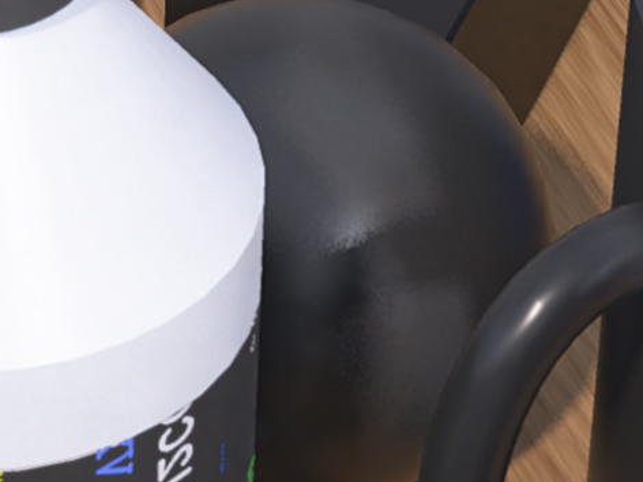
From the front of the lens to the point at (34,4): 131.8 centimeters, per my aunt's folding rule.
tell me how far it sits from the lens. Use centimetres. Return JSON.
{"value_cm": 131.8}
